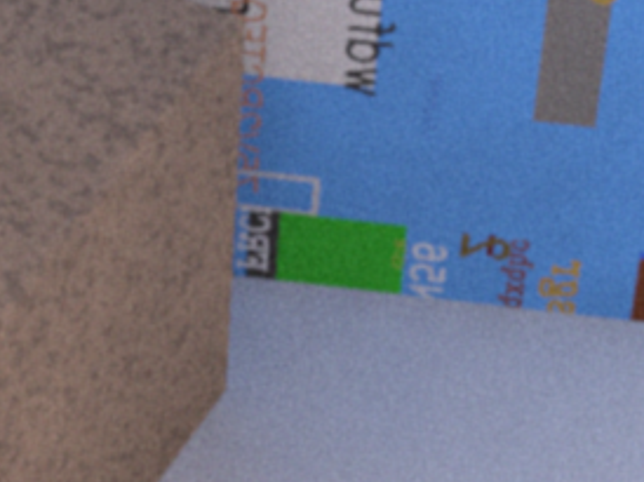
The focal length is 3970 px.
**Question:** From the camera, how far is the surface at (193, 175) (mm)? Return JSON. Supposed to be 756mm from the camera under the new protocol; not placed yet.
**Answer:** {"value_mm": 585}

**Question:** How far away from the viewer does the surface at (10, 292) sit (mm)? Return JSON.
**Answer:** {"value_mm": 539}

